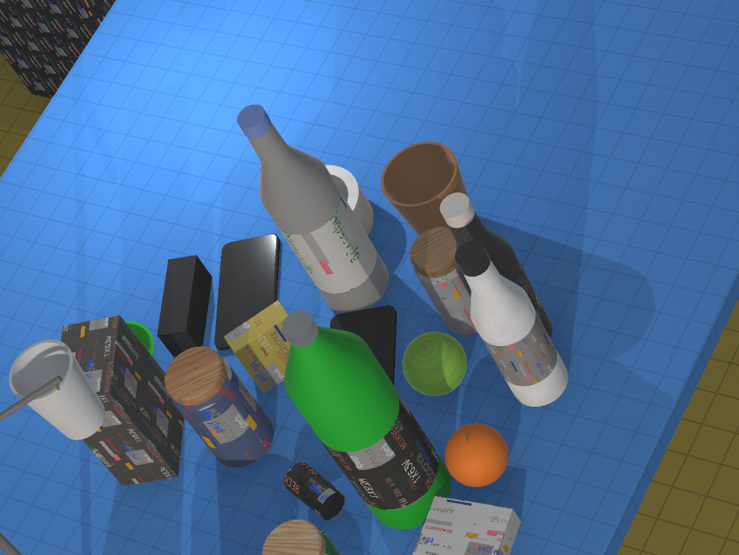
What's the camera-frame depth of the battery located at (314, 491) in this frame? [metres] 2.28 m
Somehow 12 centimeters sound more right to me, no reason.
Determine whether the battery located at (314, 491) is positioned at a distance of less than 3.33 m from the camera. yes
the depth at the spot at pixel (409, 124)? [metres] 2.57 m
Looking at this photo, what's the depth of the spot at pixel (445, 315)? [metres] 2.34 m
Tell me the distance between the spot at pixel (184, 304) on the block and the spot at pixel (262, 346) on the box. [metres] 0.14 m
